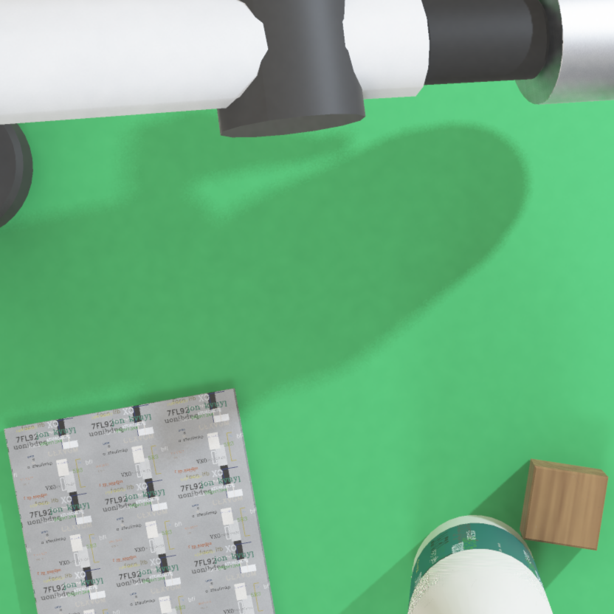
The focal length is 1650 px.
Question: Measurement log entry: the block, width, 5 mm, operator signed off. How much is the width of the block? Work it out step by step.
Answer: 5 mm can't be right, so I'll go by the picture.
Depth ≈ 111.6 cm
Endpoints: (525, 498), (602, 510)
Size in pixels = √((602 - 525)² + (510 - 498)²) = 78 px
Actual size = depth · size in pixels / focal length = 111.6 · 78 / 1650 = 5.3 cm
